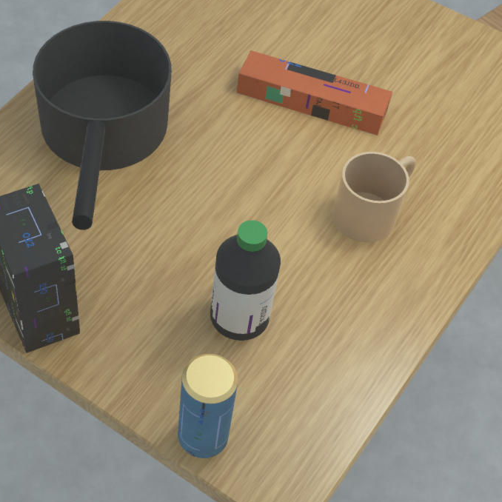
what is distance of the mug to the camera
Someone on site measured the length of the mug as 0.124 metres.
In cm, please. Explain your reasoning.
Actual span ≈ 12.4 cm (from the question)
Edge pixels: (354, 239), (383, 153)
Span in the image = √((383 - 354)² + (239 - 153)²) = 91 px
Focal length ≈ 1030 px
Depth = focal length · actual span / span in the image = 1030 · 12.4 / 91 = 140.4 cm
